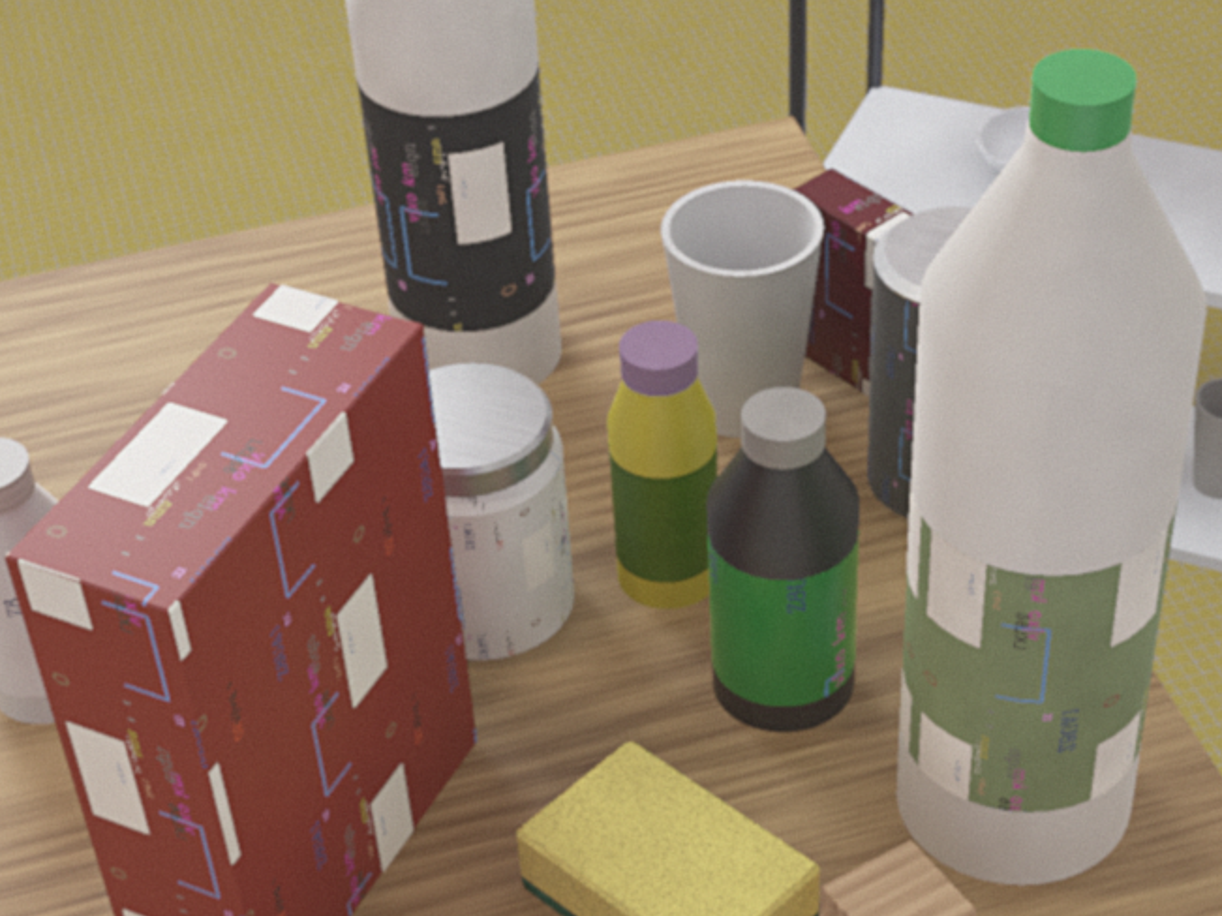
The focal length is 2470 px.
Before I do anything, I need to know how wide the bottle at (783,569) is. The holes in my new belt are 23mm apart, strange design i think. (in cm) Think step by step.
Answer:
Depth ≈ 91.1 cm
Endpoints: (708, 559), (856, 559)
Apparent span = 856 - 708 = 148 px
Actual span = depth · apparent span / focal length = 91.1 · 148 / 2470 = 5.5 cm
